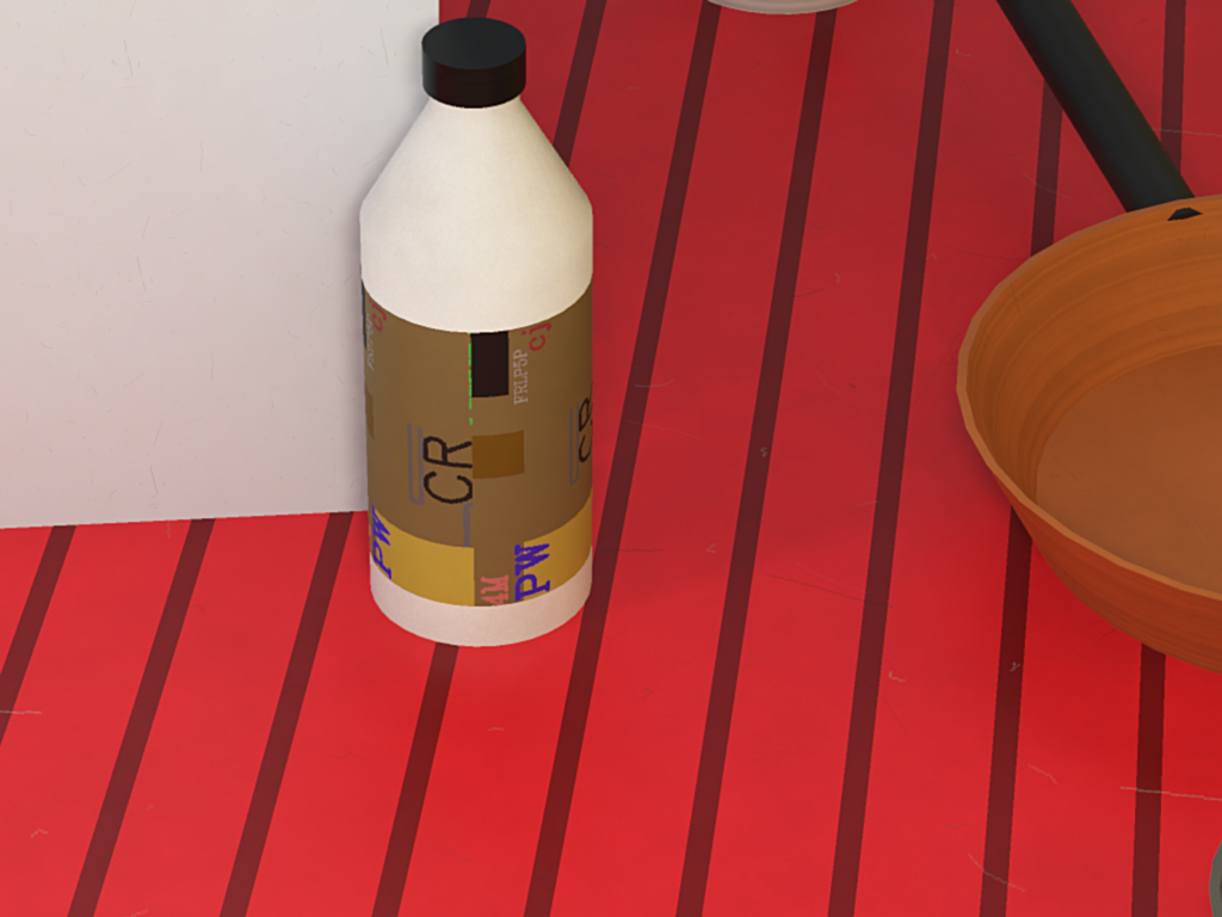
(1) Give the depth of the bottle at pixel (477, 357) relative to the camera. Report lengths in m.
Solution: roughly 1.43 m
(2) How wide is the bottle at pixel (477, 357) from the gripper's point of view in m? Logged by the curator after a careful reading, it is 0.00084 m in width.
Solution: It looks closer to 0.07 m, so I'd double-check that 0.00084 m.
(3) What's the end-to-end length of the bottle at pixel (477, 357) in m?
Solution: roughly 0.2 m
